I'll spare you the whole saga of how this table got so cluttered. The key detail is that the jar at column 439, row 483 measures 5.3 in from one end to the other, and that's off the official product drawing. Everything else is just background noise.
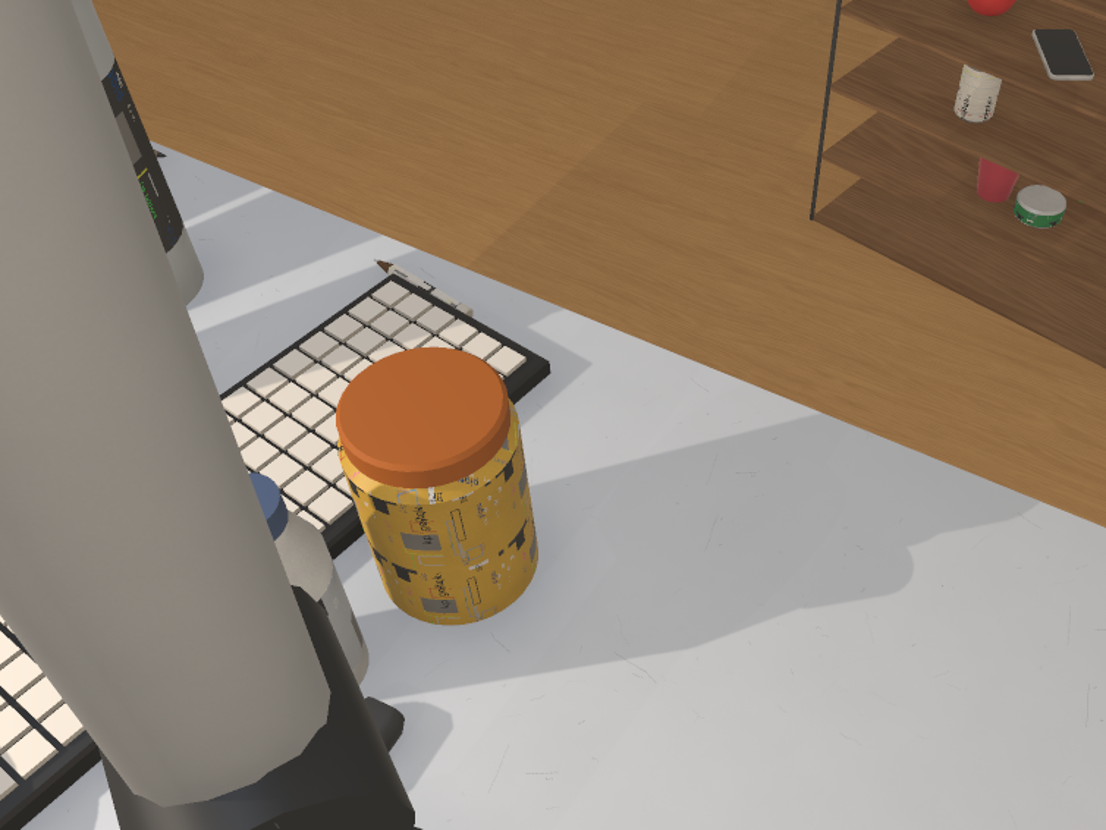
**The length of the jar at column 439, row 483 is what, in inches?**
5.3

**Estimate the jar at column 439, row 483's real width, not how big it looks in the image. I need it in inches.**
3

